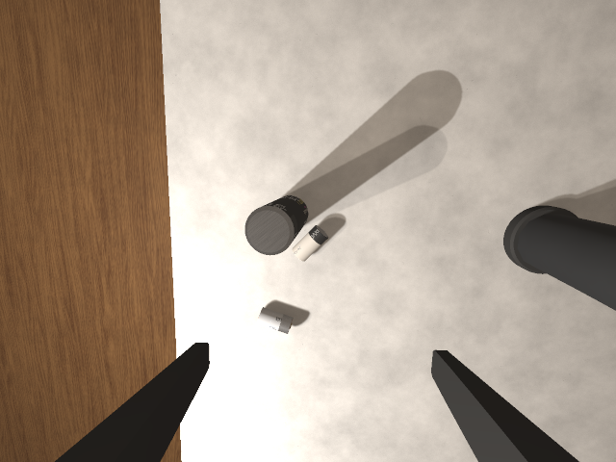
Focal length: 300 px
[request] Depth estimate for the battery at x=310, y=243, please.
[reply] Approximately 421 millimeters.
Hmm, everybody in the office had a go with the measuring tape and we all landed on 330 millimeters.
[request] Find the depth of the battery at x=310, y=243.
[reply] 330 millimeters, as you mentioned.
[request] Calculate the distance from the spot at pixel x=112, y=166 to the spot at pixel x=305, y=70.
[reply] Straight line: 988 millimeters.
